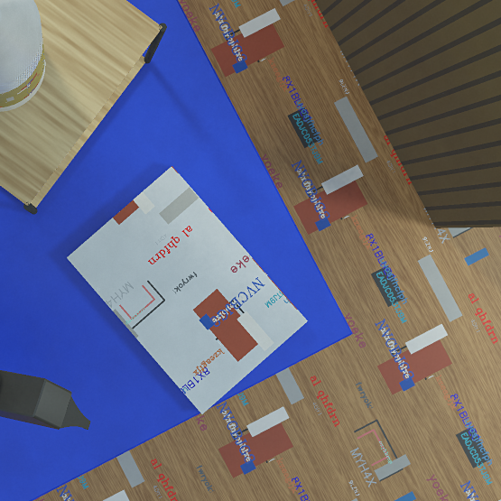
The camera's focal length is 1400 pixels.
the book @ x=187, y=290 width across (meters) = 0.15
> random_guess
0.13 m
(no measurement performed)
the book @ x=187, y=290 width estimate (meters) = 0.15
